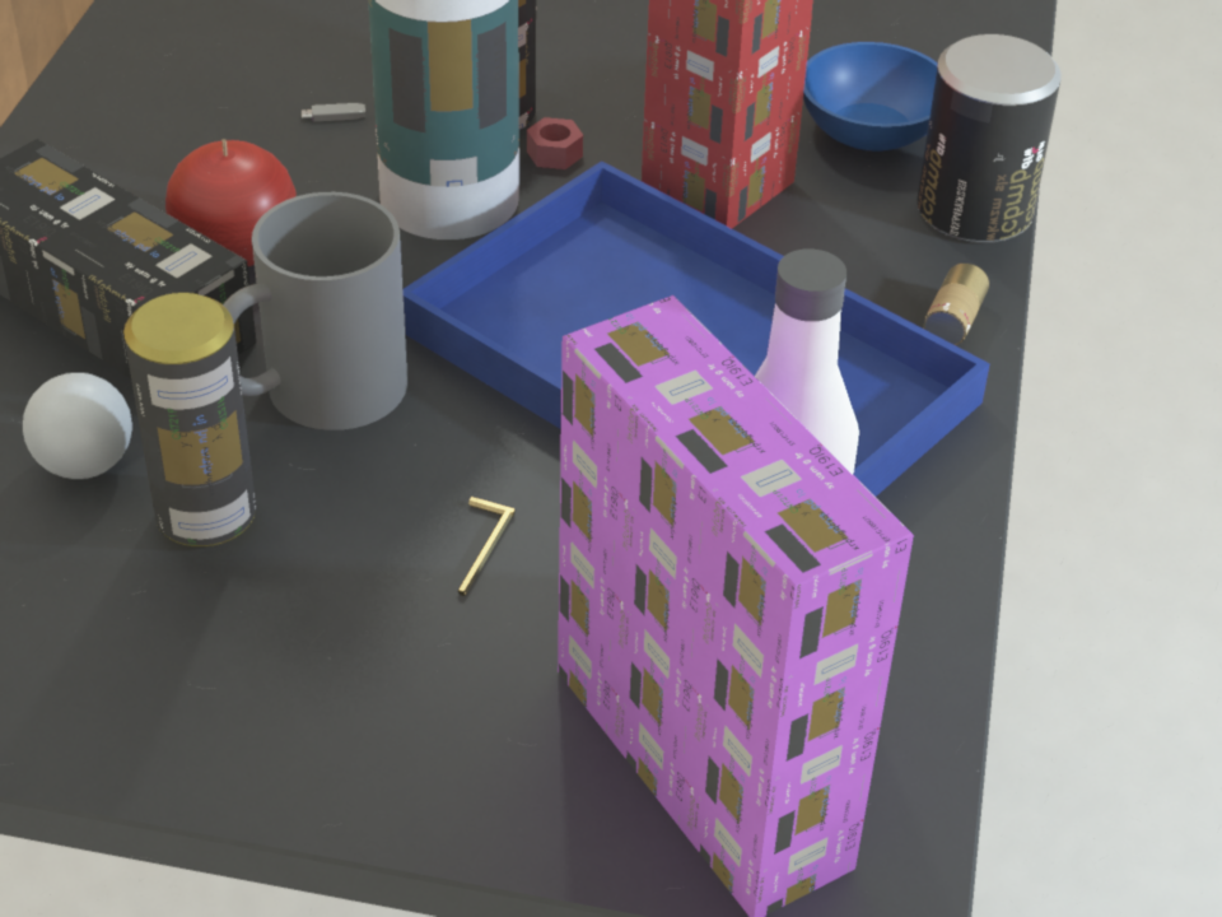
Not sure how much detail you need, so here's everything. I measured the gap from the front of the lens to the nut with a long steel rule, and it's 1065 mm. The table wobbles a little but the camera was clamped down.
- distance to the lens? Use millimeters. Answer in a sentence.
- You said it's 1065 mm.
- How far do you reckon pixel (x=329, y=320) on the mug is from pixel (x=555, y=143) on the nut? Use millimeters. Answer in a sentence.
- It comes to 228 mm.
